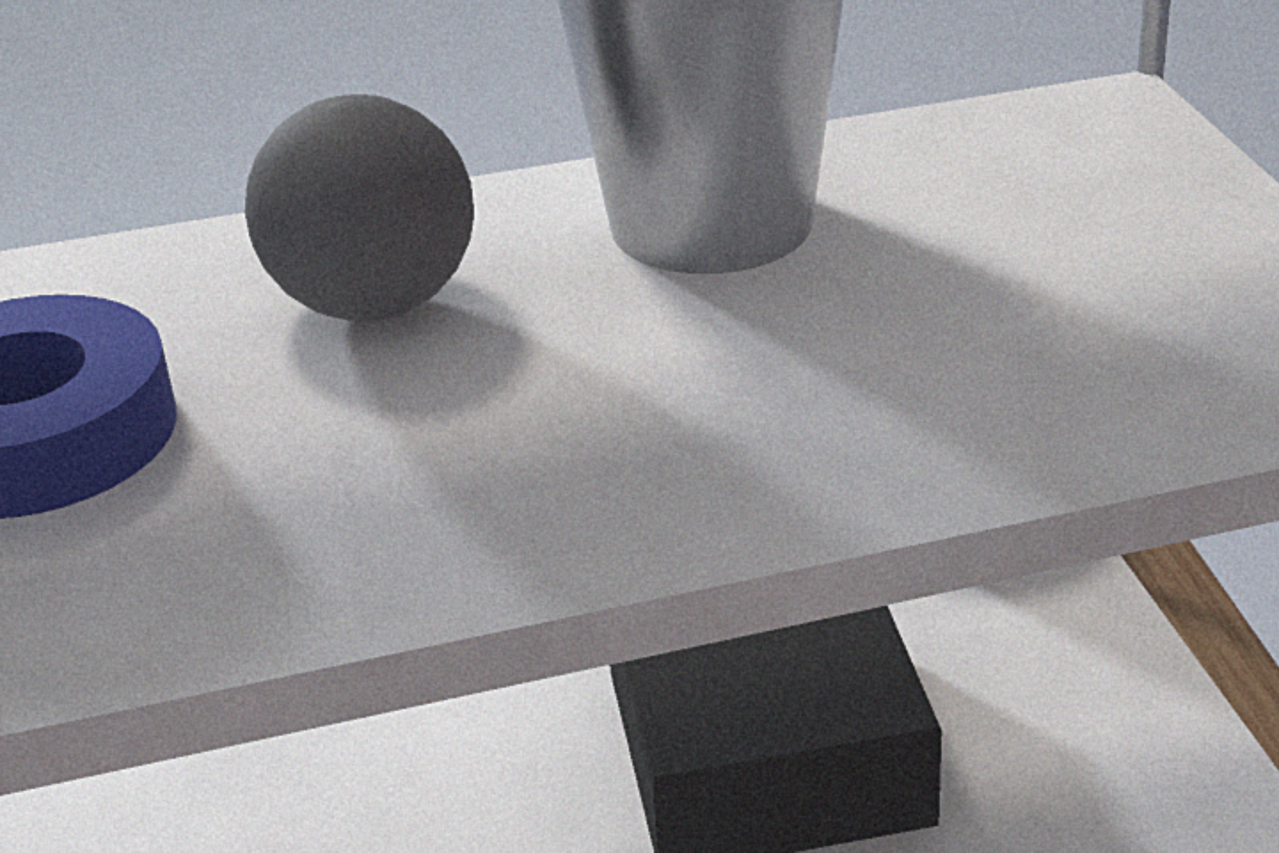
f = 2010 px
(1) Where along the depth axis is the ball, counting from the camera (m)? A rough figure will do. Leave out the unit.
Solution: 0.48
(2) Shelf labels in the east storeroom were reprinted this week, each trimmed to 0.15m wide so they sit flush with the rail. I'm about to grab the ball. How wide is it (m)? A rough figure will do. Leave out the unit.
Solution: 0.05
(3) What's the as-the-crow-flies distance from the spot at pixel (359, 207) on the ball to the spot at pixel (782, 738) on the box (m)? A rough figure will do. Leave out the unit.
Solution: 0.21
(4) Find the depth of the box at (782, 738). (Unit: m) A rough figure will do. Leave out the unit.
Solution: 0.59
